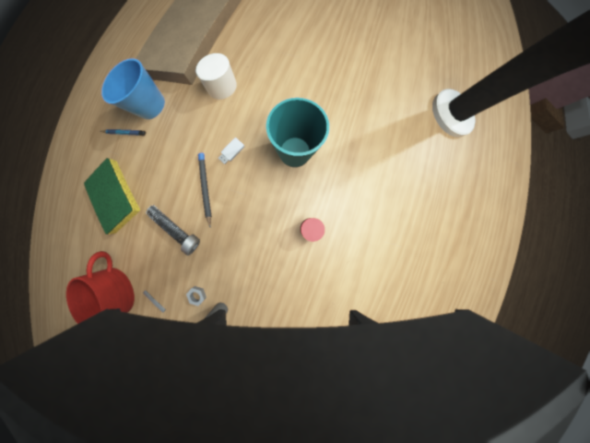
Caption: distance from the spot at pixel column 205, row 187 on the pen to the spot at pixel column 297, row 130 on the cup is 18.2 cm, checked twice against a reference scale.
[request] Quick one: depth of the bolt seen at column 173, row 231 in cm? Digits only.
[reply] 39
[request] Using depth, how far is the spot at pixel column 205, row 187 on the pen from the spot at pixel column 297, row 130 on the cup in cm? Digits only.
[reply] 18.2
